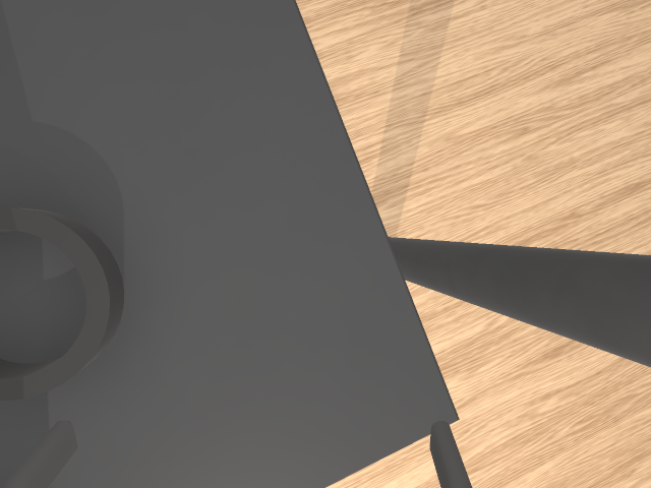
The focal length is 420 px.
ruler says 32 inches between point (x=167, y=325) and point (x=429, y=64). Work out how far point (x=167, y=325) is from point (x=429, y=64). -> 32 inches.
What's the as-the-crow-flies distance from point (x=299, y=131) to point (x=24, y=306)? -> 5 inches.
